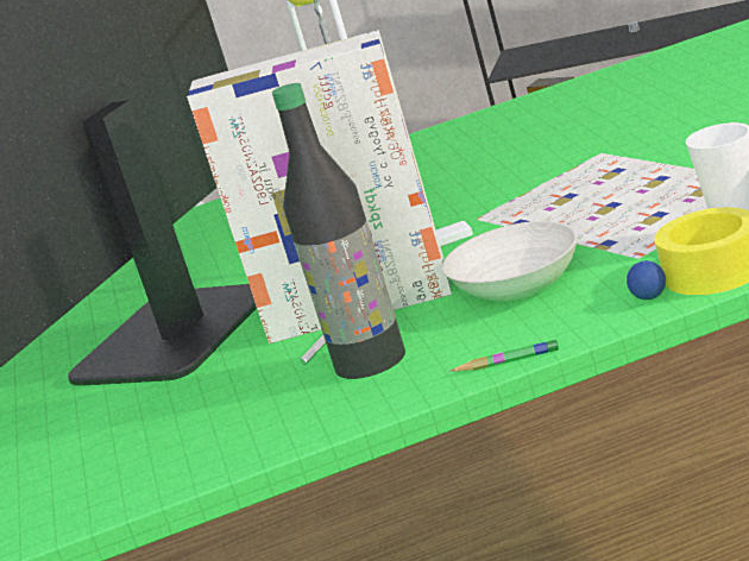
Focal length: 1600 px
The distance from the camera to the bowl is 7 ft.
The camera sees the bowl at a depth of 7 ft.
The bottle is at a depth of 6 ft.
